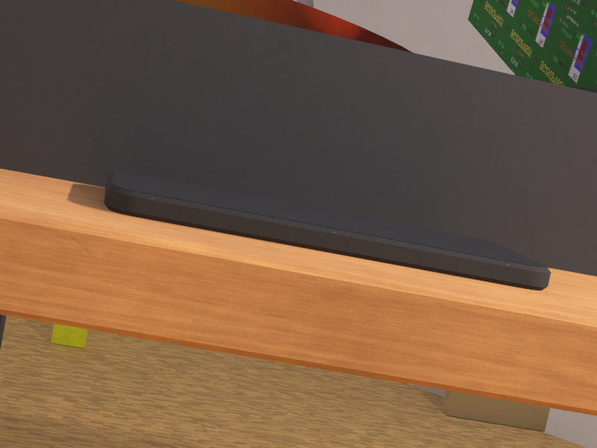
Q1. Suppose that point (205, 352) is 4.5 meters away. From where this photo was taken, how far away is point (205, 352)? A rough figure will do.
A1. 4.5 meters

